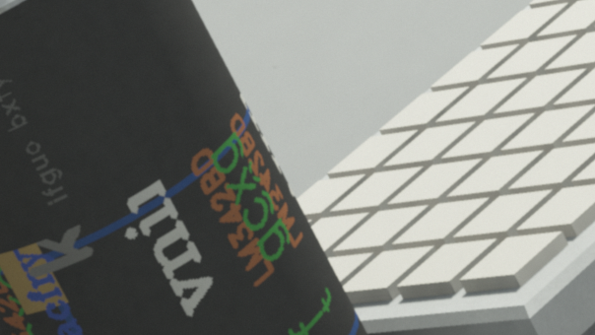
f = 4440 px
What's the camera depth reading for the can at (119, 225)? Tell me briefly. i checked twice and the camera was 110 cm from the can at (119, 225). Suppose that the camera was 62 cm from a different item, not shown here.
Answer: 110 cm from the camera.
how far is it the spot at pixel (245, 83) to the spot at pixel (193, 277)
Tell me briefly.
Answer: Straight line: 42.1 cm.
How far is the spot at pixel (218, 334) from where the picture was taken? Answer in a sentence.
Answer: It's 111.2 cm away.
